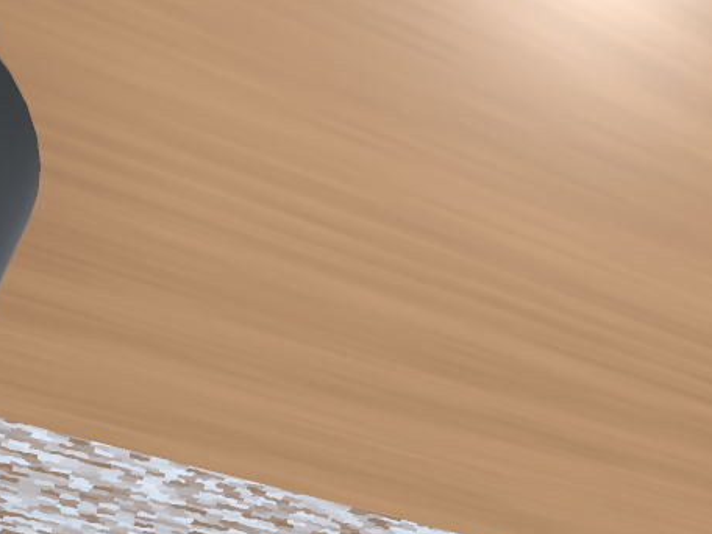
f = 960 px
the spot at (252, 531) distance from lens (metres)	1.59
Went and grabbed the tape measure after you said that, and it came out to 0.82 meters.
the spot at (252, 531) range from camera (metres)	0.82
